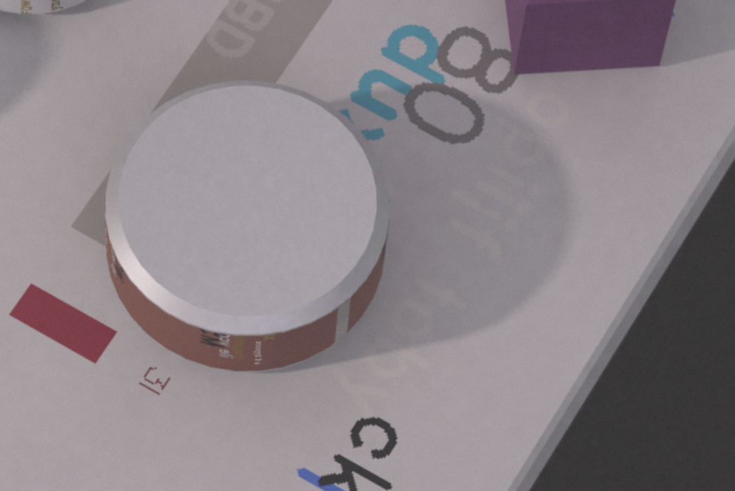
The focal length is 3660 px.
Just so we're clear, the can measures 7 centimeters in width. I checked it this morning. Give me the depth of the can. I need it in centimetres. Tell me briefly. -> The range from the camera to the can is 90 centimeters.
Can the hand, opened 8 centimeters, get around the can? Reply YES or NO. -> YES
